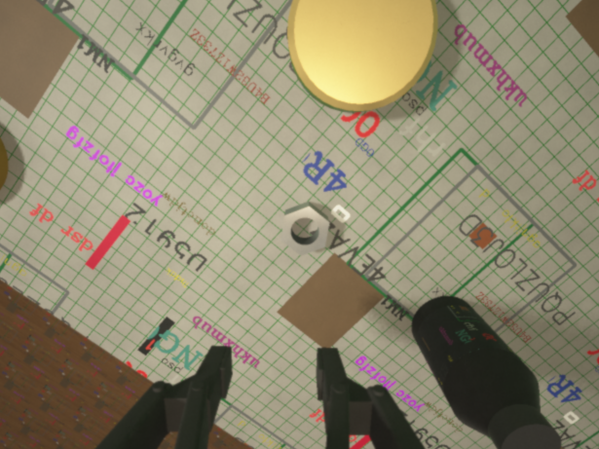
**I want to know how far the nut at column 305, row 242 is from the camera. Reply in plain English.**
About 25.6 cm from the camera.

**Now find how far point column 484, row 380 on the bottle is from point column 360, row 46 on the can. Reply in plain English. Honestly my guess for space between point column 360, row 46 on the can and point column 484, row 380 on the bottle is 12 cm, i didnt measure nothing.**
Estimated: 20.2 cm.

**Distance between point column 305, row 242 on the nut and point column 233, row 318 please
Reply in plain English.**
Estimated: 9.2 cm.

